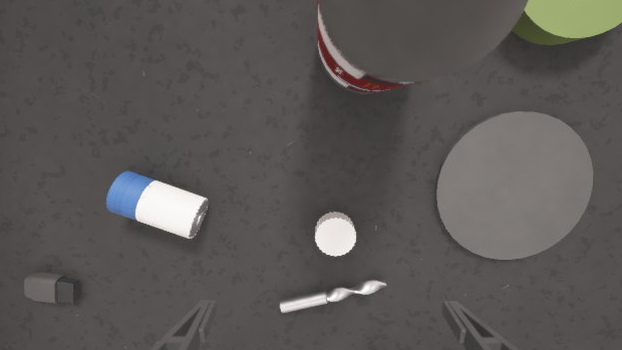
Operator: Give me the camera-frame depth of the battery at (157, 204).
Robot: 18.3cm
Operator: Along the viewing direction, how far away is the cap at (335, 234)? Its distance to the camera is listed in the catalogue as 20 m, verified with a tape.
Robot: That 20 m doesn't fit this picture. I'd estimate 19.8cm.
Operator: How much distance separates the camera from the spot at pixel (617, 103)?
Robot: 19cm
